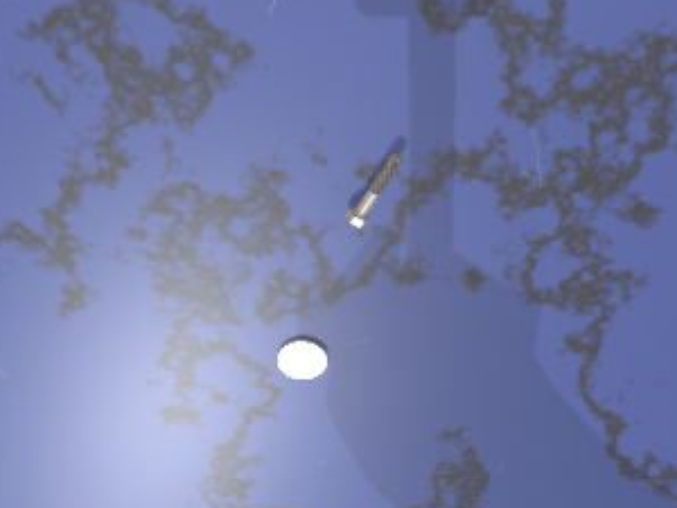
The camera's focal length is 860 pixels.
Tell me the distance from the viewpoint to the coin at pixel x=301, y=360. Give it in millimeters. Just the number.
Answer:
376
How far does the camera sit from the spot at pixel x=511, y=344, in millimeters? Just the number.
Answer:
372
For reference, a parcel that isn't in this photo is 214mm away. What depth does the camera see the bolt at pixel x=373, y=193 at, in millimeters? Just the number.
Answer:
323
